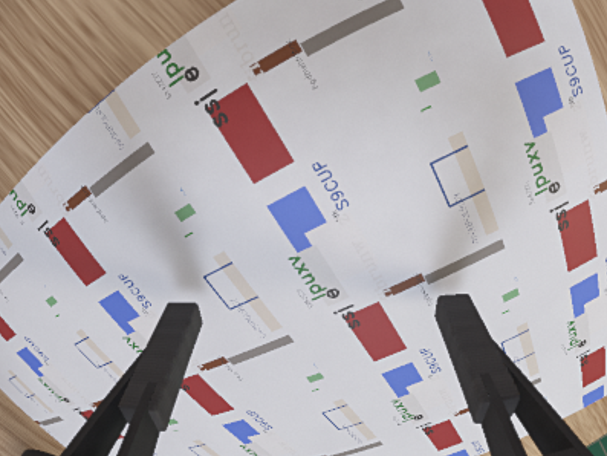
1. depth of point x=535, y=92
About 3.4 inches.
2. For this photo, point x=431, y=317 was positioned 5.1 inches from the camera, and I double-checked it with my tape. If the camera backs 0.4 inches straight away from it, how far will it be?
5.5 inches.
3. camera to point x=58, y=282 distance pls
About 5.3 inches.
